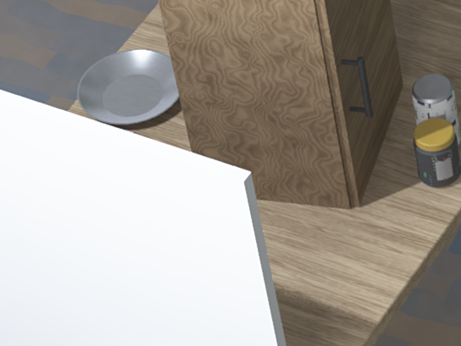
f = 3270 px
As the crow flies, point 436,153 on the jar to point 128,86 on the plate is 60 centimetres.
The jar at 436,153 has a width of 7 centimetres.
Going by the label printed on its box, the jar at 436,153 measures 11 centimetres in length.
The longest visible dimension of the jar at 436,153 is 11 centimetres.
